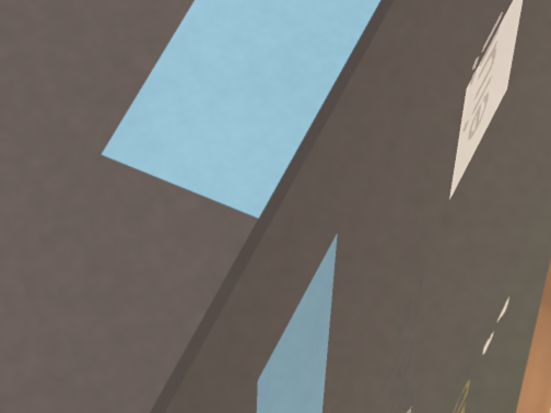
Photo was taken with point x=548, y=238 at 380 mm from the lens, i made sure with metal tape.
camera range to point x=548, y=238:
380 mm
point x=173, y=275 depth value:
191 mm
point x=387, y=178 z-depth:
235 mm
